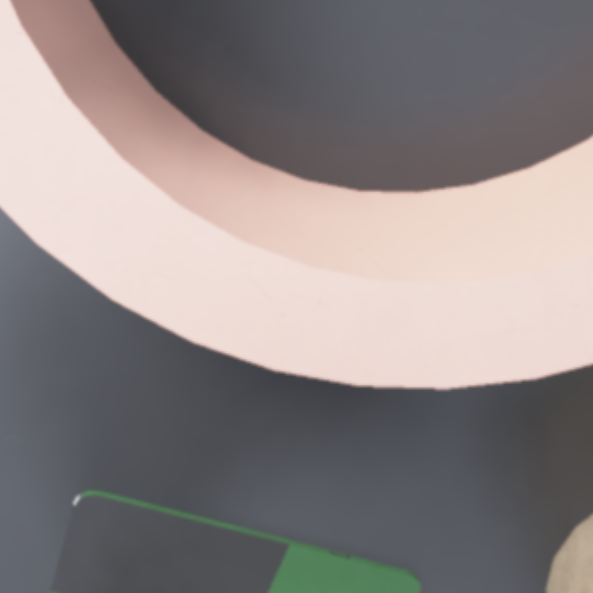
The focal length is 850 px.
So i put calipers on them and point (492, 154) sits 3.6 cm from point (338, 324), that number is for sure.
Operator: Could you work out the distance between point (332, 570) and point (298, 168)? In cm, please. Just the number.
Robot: 7.1
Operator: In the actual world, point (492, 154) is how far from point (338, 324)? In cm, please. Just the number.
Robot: 3.6
